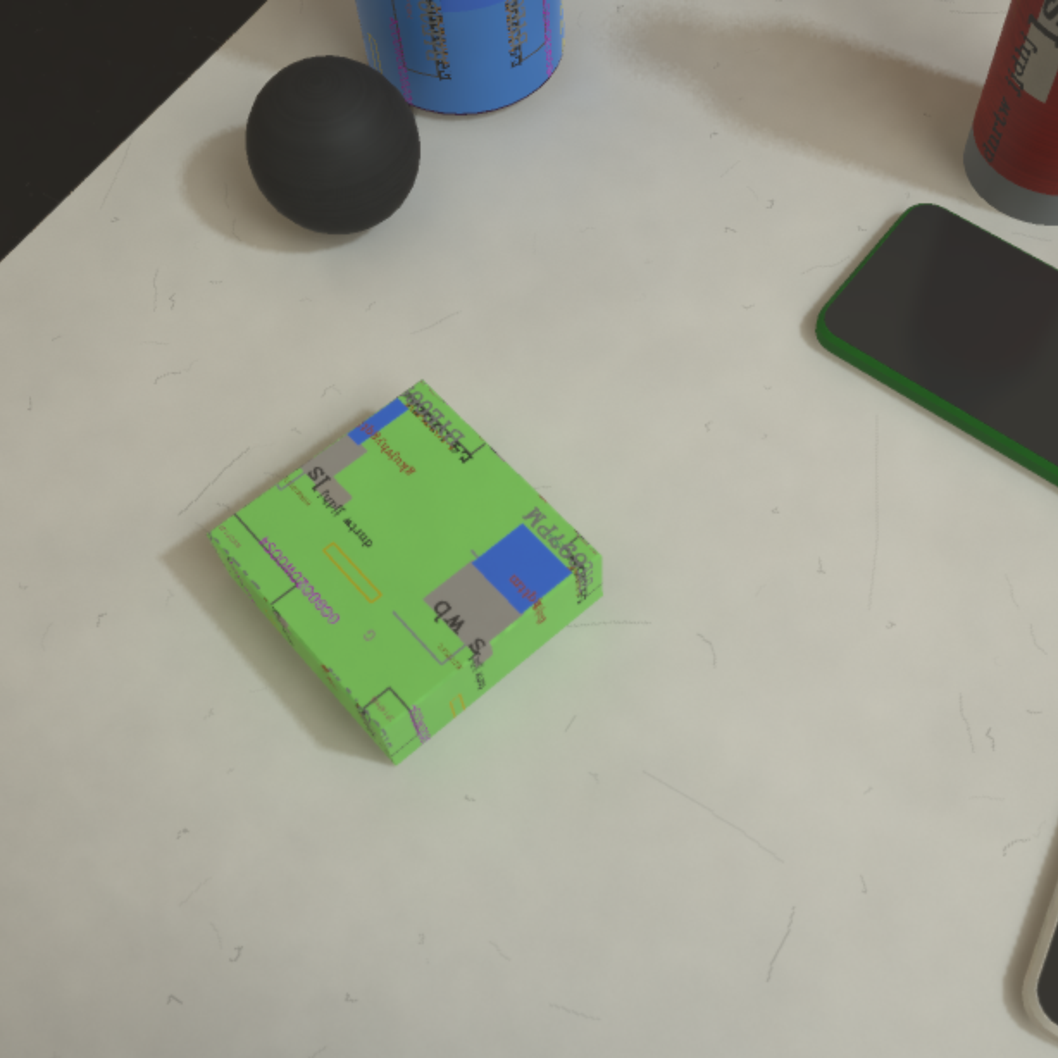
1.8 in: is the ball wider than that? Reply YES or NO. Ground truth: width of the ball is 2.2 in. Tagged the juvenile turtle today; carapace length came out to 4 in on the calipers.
YES.
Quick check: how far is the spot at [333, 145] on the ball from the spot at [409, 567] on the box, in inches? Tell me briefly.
It comes to 5.7 in.
